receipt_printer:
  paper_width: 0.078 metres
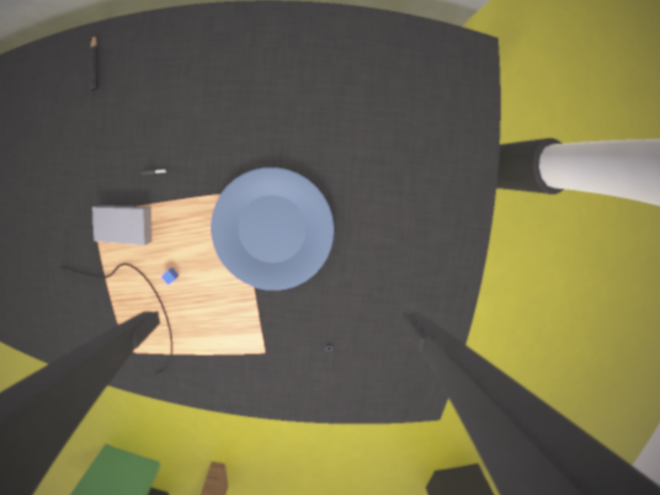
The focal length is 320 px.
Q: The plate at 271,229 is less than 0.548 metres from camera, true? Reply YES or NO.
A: YES
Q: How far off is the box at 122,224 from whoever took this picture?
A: 0.379 metres
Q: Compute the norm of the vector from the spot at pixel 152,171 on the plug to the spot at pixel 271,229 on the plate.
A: 0.19 metres
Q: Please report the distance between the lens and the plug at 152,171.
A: 0.384 metres
